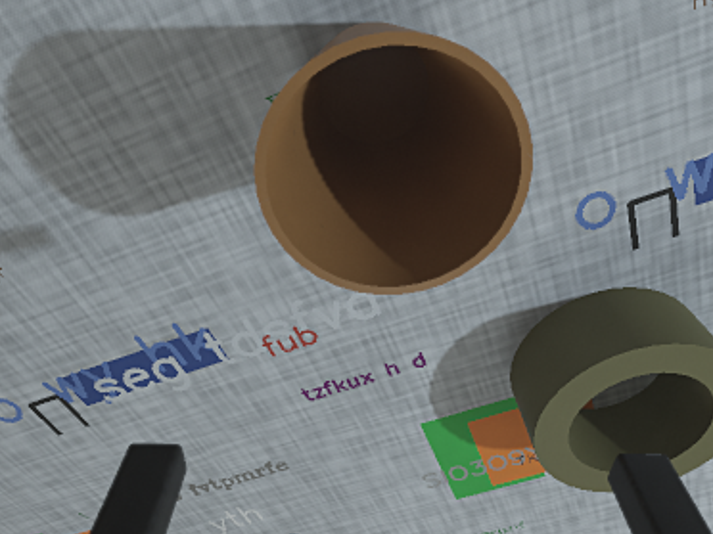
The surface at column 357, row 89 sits 22.9 cm from the camera.
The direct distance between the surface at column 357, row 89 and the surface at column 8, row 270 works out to 20 cm.
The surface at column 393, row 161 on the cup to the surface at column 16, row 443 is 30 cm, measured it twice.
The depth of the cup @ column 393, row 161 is 22.2 cm.
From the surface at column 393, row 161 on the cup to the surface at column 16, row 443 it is 30 cm.
